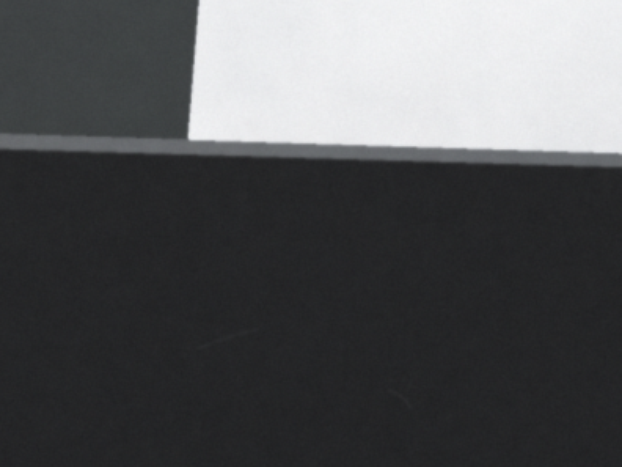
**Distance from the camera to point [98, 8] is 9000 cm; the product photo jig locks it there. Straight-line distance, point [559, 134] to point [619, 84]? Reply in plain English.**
Looks like 2.4 cm.

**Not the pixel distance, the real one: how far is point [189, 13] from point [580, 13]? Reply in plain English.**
I'd say 361.2 cm.

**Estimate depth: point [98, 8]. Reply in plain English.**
Roughly 457.4 cm. The 9000 cm figure must have the wrong number or unit.

